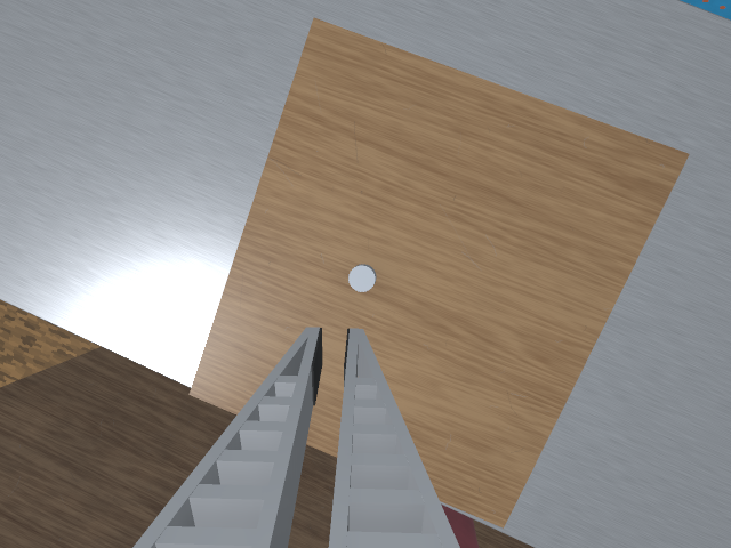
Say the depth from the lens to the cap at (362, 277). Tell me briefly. The cap at (362, 277) sits 41.1 centimeters from the camera.
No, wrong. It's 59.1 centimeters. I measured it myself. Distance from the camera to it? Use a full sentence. Relative to the camera, the cap at (362, 277) sits at a depth of 59.1 centimeters.
